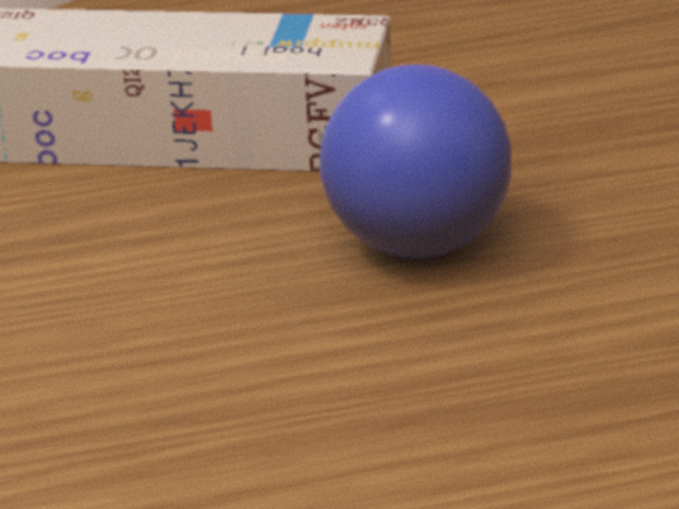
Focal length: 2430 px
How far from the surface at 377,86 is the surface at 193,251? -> 8.5 cm
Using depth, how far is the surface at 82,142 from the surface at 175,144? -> 3.3 cm
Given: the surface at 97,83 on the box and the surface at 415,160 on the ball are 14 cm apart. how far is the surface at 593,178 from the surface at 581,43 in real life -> 10.9 cm
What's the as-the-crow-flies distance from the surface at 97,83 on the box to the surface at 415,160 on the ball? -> 14 cm
